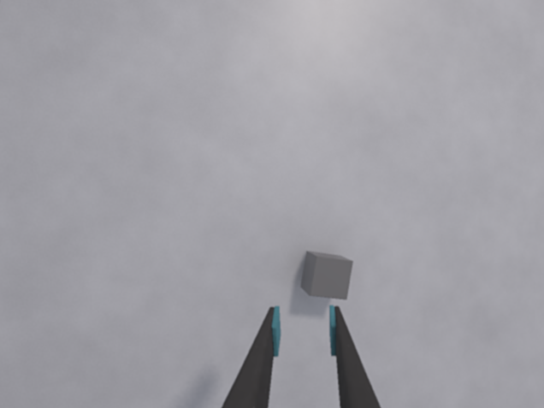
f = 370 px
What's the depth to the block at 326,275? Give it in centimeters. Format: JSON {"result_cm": 23.3}
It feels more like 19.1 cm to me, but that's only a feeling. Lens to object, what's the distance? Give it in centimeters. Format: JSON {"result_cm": 23.3}
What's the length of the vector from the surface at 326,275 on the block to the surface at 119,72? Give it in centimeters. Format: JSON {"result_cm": 18.2}
